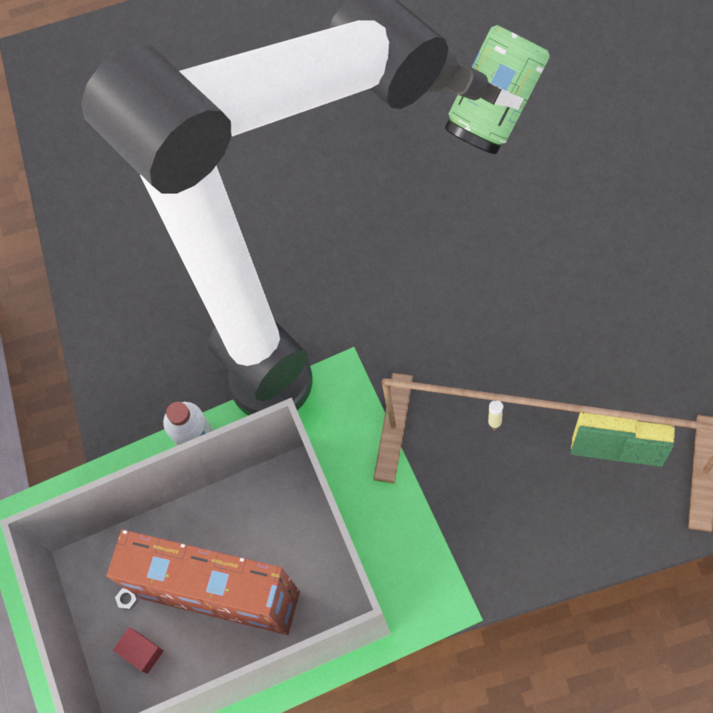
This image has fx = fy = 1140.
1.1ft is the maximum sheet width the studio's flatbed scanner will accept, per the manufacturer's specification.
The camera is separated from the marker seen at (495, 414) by 4.7ft.
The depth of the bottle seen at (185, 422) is 5ft.
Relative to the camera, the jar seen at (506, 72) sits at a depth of 4.8ft.
